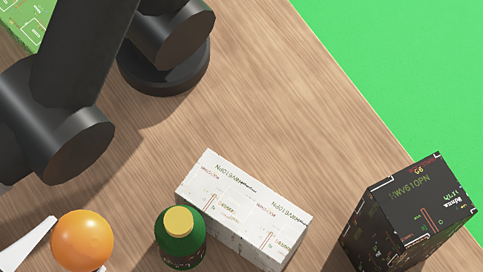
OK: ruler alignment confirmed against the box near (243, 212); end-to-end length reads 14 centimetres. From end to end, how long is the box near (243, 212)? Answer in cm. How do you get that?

Physical size = 14.0 cm, as given
No estimate is needed, so the answer is 14.0 cm.
